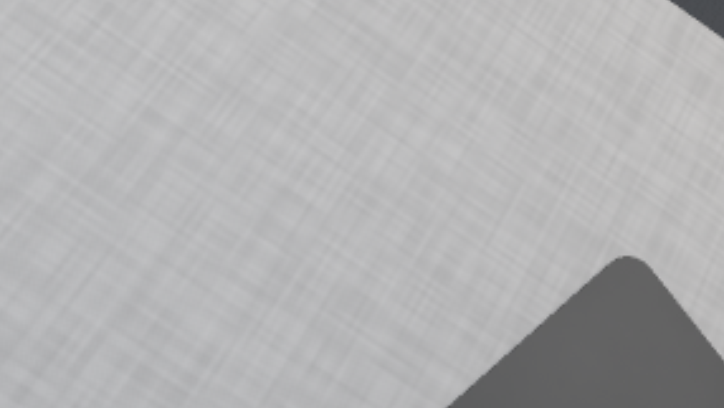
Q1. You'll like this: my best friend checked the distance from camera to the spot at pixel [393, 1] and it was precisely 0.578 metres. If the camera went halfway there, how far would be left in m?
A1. 0.289 metres

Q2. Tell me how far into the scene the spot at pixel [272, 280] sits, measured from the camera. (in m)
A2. 0.509 metres

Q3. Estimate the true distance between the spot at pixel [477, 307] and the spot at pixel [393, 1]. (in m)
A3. 0.198 metres

